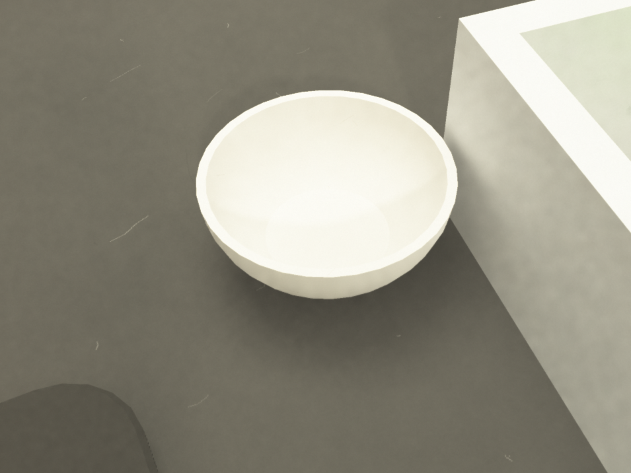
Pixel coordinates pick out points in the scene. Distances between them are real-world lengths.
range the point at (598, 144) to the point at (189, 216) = 14.6 cm
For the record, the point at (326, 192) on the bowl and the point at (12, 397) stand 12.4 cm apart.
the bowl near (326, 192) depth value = 29.2 cm
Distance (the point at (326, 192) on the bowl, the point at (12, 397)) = 12.4 cm
